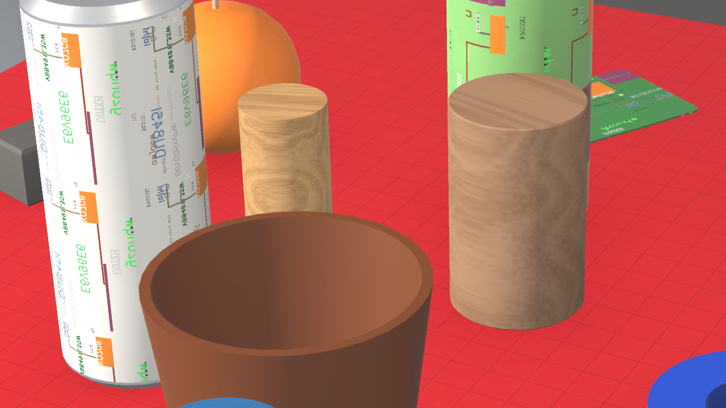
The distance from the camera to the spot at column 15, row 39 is 2887 millimetres.
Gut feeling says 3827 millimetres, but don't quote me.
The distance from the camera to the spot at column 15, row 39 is 2887 millimetres.
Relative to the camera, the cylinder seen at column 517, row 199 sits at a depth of 620 millimetres.
